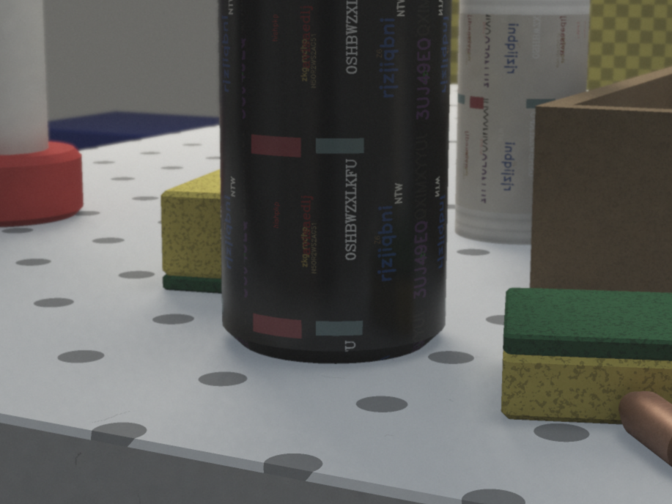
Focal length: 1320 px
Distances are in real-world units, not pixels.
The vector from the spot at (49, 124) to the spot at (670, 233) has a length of 200.1 centimeters.
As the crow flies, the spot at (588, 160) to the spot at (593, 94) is 7 centimeters.
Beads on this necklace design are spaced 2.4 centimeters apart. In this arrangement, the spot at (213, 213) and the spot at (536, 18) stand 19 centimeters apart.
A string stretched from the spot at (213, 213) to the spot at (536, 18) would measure 19 centimeters.
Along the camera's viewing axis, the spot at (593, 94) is 58.3 centimeters out.
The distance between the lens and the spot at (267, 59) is 41.9 centimeters.
